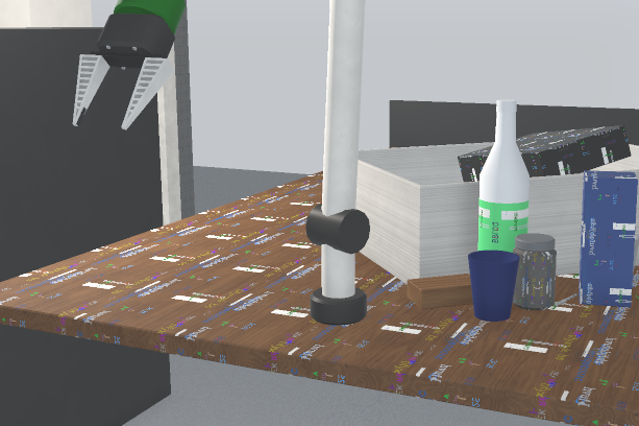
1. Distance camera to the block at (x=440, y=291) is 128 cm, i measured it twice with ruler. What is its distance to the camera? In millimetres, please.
1280 mm
